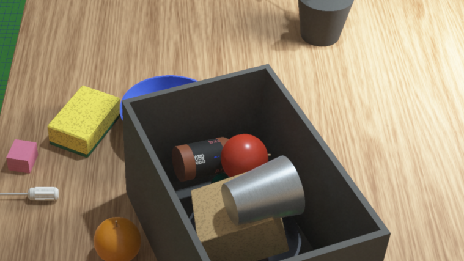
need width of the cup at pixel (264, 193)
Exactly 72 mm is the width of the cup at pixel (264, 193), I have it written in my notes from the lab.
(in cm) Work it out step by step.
Actual size ≈ 7.2 cm (your figure)
Answer: 7.2 cm
